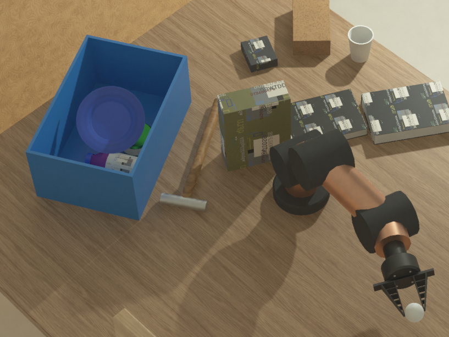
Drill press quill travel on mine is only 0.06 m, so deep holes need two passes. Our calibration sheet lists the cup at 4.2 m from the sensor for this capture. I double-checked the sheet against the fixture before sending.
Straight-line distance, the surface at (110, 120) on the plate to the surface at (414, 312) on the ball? Between the surface at (110, 120) on the plate and the surface at (414, 312) on the ball, the distance is 1.1 m.
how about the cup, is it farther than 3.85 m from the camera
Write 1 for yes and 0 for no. 1
